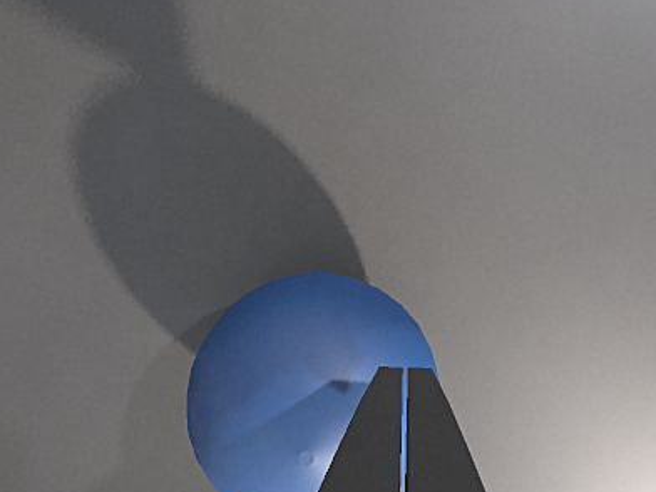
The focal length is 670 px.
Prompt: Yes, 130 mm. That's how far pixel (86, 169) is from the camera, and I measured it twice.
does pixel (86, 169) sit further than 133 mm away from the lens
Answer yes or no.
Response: no

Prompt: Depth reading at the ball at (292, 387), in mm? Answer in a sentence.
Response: It's 94 mm away.

